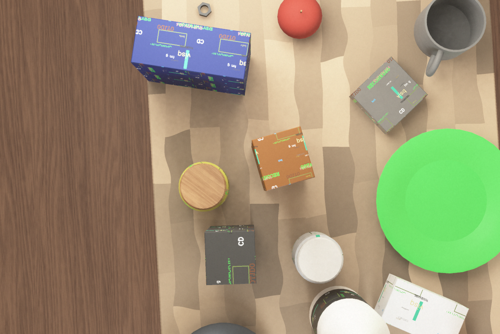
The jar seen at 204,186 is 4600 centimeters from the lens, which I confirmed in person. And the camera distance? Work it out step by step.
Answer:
4600 centimeters can't be right, so I'll go by the picture.
True span ≈ 7.0 cm
Endpoints: (186, 169), (221, 204)
Span in pixels = √((221 - 186)² + (204 - 169)²) = 49 px
Focal length ≈ 900 px
Distance = focal length · true span / span in pixels = 900 · 7.0 / 49 = 128.6 cm
